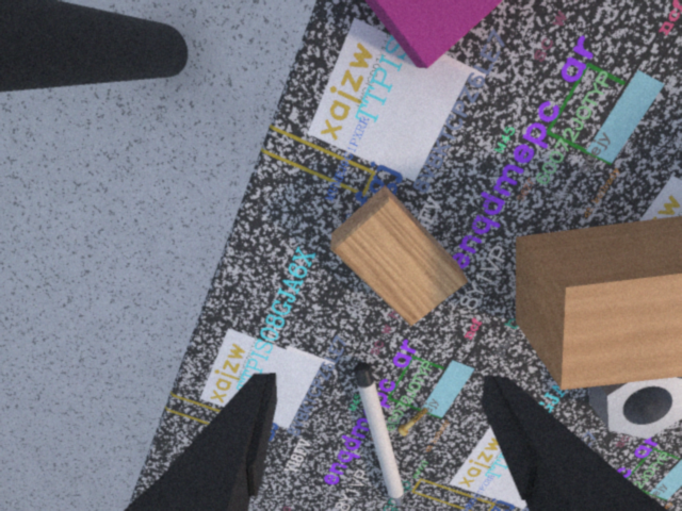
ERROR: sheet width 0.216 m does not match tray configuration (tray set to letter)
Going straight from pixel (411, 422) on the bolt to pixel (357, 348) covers 0.055 m.
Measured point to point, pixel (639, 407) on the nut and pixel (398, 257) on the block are 0.163 m apart.
